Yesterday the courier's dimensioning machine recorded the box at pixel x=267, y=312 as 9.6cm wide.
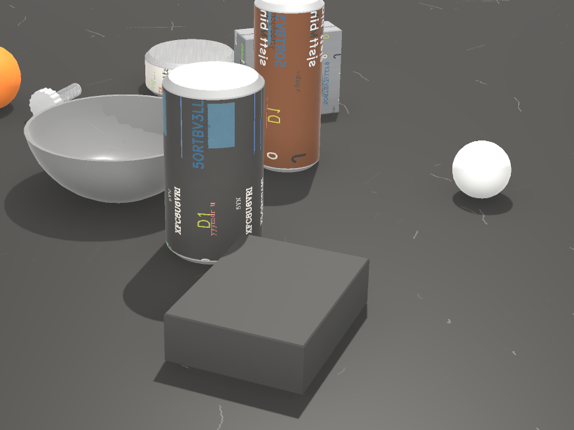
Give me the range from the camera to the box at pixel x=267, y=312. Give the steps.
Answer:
Actual size = 9.6 cm (as stated)
Edges: (188, 290), (347, 329)
Size in pixels = sqrt((347 - 188)**2 + (329 - 290)**2) = 164 px
Focal length ~ 1180 px
Distance = focal length * actual size / size in pixels = 1180 * 9.6 / 164 = 69.1 cm
